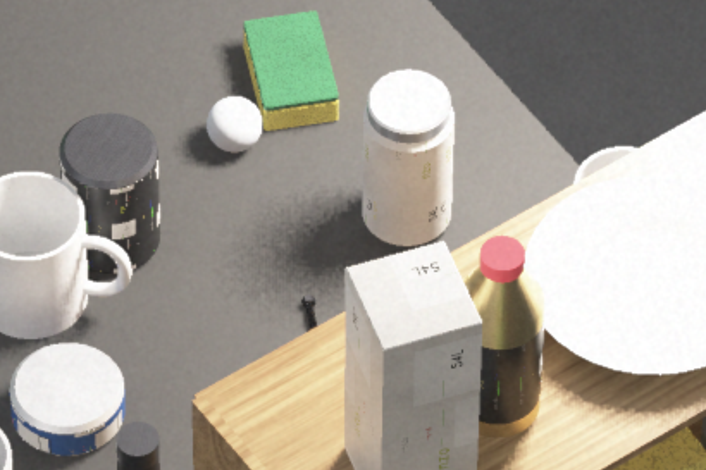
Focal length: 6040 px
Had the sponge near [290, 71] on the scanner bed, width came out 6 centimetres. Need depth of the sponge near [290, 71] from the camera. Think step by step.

Actual size = 6.0 cm (your figure)
Endpoints: (251, 80), (330, 60)
Apparent size = √((330 - 251)² + (80 - 60)²) = 81 px
Depth = focal length × actual size / apparent size = 6040 × 6.0 / 81 = 447.4 cm
